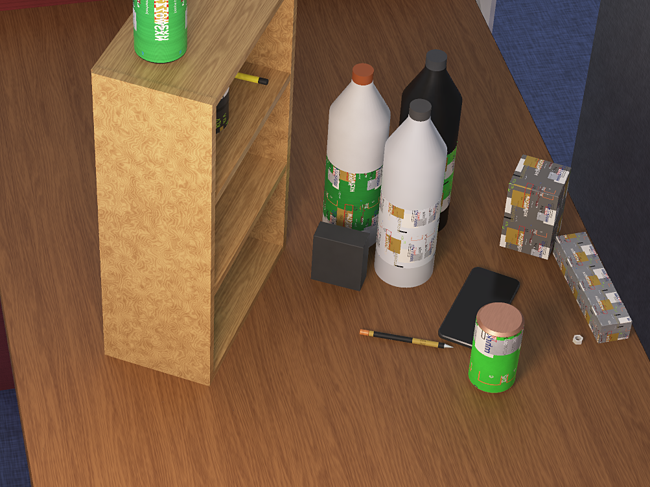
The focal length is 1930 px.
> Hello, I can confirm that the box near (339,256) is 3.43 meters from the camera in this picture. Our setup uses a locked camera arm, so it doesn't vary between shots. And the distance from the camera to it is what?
3.43 meters
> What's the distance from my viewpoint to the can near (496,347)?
3.23 meters
